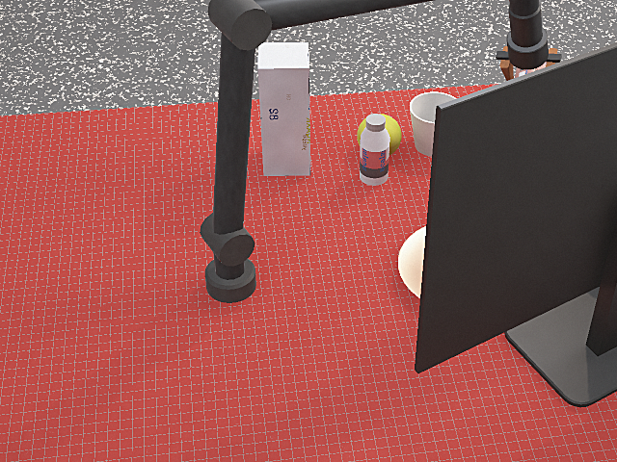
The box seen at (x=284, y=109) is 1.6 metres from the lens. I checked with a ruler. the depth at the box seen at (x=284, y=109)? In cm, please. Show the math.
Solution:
Distance from the camera = 160.0 cm (given)
There's nothing to calculate: the depth is 160.0 cm.
